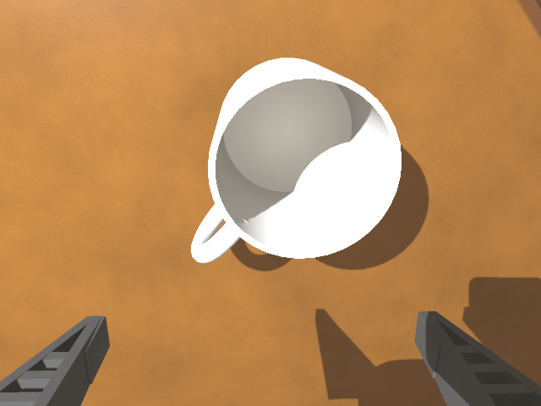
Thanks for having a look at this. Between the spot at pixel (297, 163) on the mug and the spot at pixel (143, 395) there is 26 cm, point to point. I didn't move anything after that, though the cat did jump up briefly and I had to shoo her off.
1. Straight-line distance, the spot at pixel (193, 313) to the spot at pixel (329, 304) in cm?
11.8 cm.
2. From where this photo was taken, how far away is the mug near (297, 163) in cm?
36.1 cm.
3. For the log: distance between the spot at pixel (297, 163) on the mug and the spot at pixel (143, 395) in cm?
26 cm.
